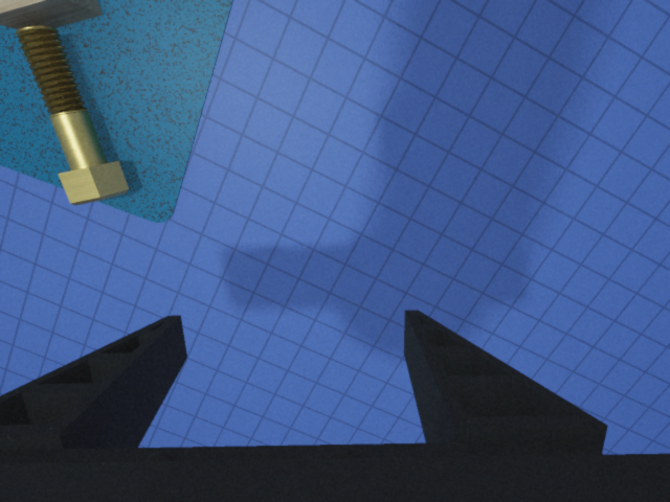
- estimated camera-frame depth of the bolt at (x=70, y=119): 220 millimeters
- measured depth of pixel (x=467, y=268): 273 millimeters
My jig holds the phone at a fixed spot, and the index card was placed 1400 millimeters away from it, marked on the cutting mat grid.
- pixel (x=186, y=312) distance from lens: 285 millimeters
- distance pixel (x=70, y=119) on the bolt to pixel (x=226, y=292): 136 millimeters
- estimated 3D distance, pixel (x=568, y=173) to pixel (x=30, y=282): 365 millimeters
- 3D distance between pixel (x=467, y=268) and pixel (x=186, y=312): 197 millimeters
